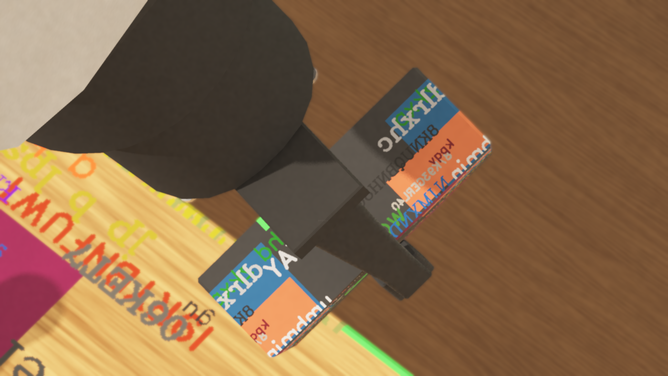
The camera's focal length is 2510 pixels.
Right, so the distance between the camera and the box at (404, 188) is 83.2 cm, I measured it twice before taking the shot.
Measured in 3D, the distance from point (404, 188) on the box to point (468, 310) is 151.2 cm.
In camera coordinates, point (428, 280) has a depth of 235.1 cm.
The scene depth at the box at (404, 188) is 83.2 cm.
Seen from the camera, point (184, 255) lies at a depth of 136.8 cm.
